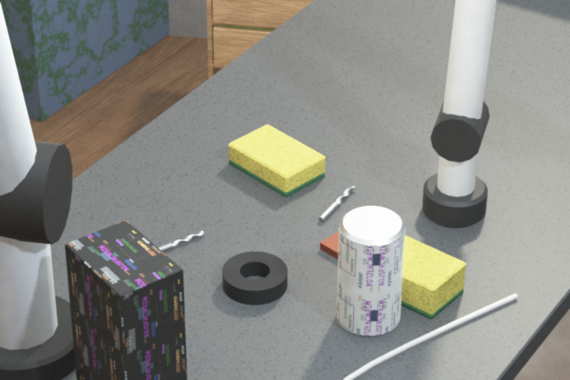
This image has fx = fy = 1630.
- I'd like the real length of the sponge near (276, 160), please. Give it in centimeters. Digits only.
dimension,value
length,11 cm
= 11
